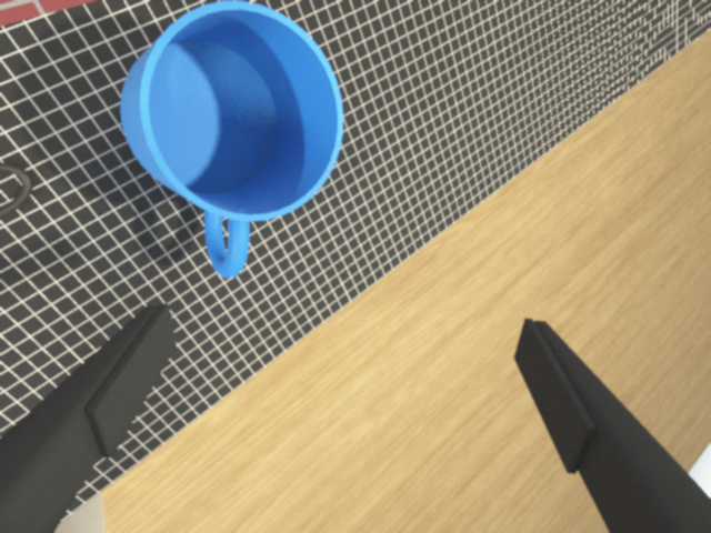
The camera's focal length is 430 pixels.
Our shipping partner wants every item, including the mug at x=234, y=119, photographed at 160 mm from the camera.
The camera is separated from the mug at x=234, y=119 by 259 mm.
